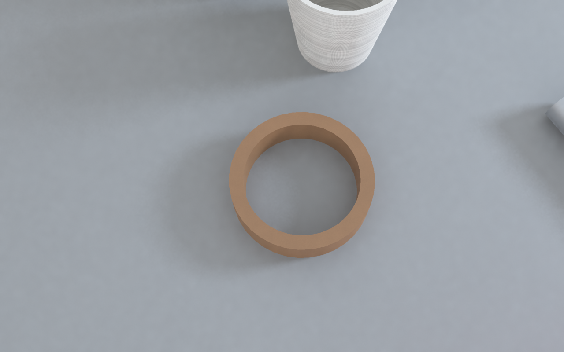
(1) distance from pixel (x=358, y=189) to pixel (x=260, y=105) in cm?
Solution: My estimate is 9.5cm.
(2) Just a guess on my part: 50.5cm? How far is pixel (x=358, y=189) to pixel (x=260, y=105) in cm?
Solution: Just about 9.5cm.
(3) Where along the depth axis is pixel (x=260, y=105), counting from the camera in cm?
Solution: 45.4cm from the camera.
